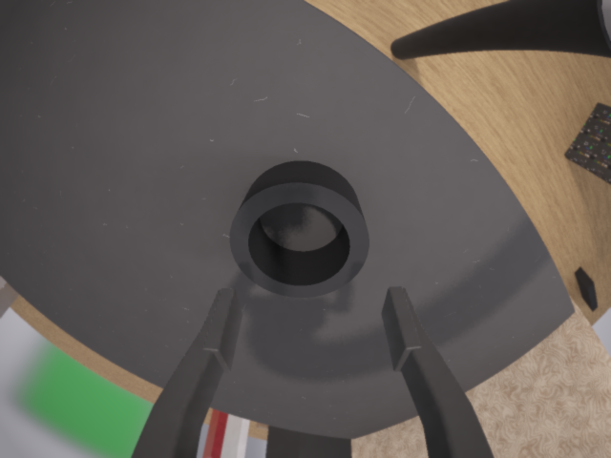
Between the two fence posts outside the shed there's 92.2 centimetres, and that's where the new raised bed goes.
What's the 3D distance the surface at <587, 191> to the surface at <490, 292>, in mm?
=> 1815
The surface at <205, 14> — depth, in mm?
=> 144
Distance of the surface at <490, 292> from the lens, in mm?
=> 287
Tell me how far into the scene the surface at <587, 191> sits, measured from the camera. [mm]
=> 1028
